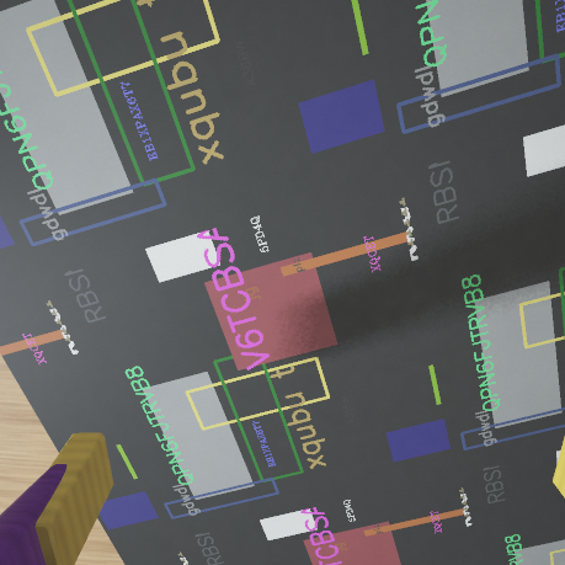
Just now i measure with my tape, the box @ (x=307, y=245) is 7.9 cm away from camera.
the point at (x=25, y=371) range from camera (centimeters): 8.9
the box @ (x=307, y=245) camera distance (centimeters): 7.9
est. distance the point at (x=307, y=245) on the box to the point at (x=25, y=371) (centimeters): 6.5
